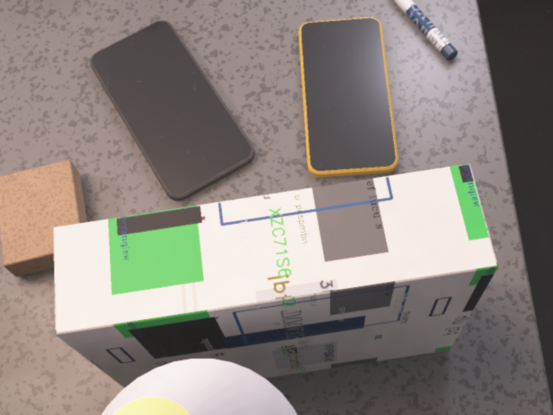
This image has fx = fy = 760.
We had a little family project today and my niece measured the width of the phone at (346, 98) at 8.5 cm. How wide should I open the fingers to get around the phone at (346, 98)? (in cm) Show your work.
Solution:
Actual span = 8.5 cm (from the question)
No estimate is needed, so the answer is 8.5 cm.
